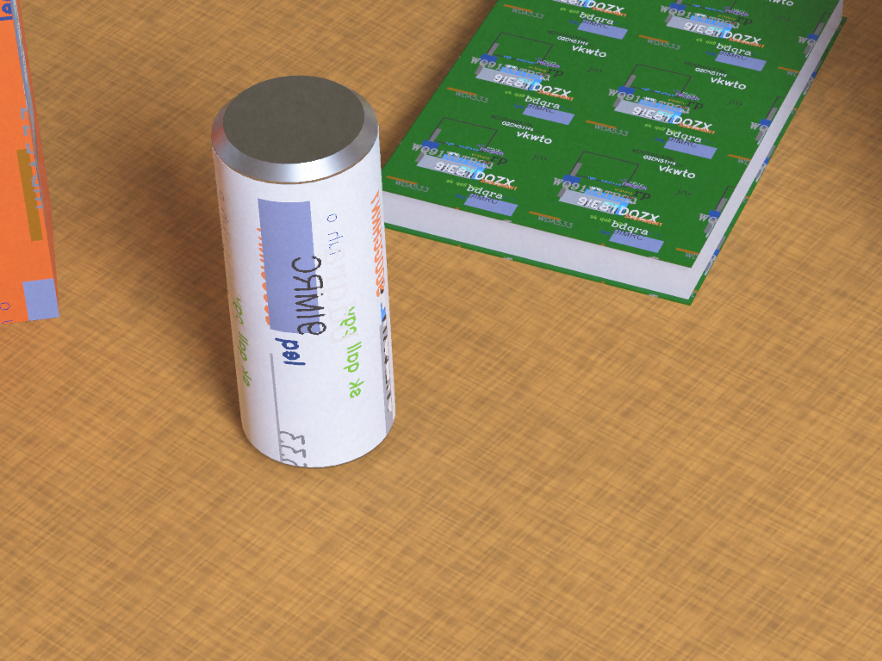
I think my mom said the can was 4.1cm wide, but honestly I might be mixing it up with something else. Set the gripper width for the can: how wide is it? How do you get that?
Distance from the camera ≈ 101.4 cm
Edge pixels: (225, 277), (386, 267)
Span in pixels = √((386 − 225)² + (277 − 267)²) = 161 px
Focal length ≈ 3110 px
Real span = distance from the camera × span in pixels / focal length = 101.4 × 161 / 3110 = 5.2 cm
